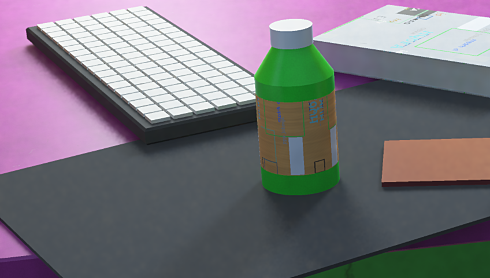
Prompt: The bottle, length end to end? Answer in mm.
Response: 123mm

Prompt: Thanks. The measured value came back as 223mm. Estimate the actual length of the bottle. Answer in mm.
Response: 223mm

